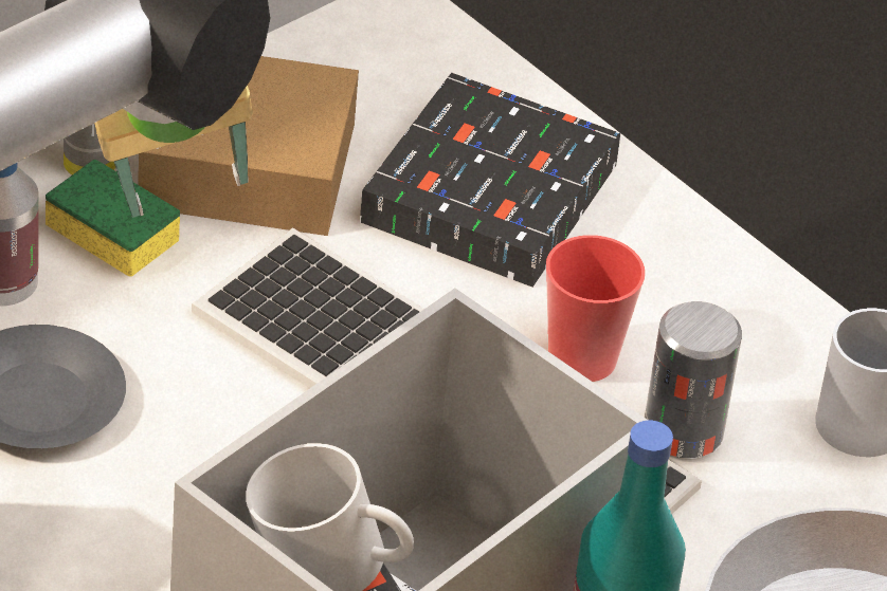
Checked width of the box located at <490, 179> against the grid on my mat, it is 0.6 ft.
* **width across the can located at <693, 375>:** 0.2 ft.
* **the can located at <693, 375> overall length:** 0.5 ft.
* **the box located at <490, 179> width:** 0.6 ft.
